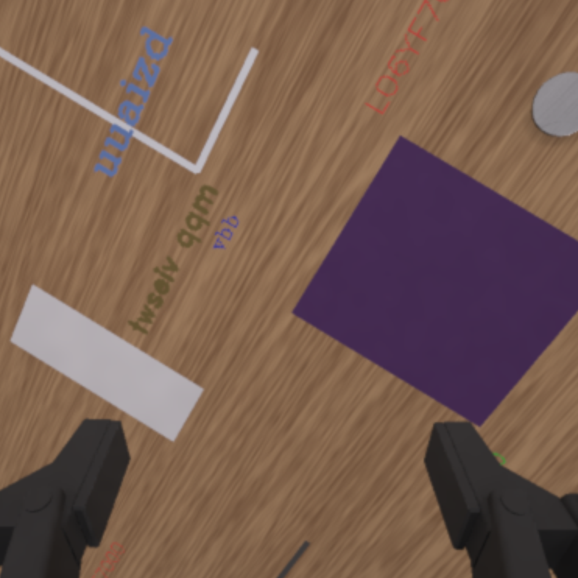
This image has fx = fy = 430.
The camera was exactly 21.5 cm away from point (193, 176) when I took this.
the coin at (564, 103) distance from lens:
18.4 cm
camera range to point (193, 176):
21.5 cm
